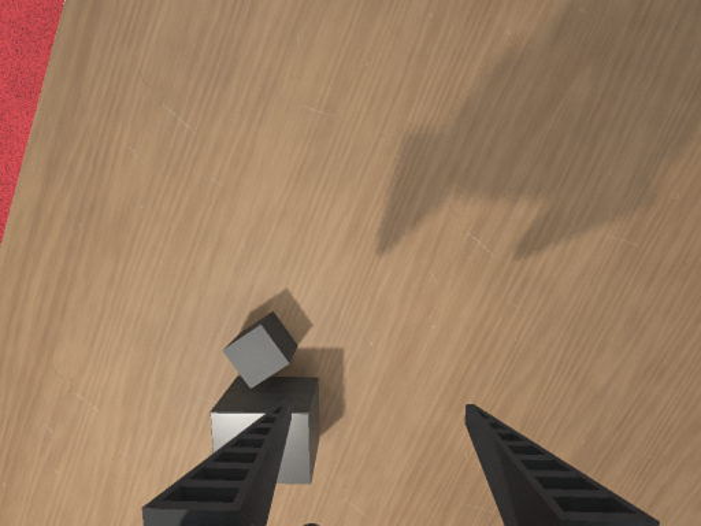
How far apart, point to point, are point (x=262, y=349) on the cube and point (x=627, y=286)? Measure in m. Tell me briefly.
Looks like 0.214 m.
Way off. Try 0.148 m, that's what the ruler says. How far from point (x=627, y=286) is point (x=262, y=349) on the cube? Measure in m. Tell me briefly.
From what you told me, 0.148 m.
